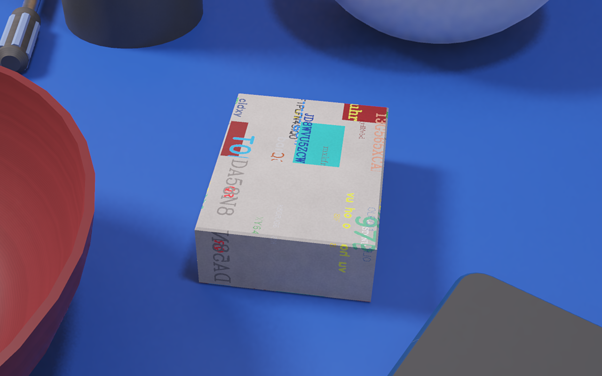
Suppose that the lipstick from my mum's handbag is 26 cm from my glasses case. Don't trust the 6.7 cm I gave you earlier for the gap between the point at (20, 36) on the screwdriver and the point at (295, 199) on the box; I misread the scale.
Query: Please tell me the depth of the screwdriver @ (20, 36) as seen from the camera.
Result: 40.7 cm
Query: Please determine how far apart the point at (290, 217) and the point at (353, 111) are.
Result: 7 cm
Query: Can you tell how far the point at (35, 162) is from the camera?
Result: 29.6 cm
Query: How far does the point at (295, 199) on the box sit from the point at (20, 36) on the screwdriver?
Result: 19 cm
